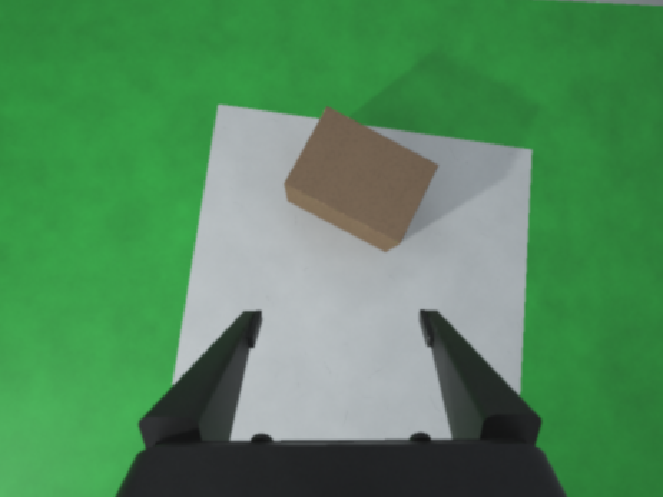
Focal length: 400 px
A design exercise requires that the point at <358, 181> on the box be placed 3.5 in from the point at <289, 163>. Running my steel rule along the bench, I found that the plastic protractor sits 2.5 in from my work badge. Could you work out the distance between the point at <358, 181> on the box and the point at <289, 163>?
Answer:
roughly 4.2 in
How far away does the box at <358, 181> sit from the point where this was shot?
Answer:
14.5 in or so.
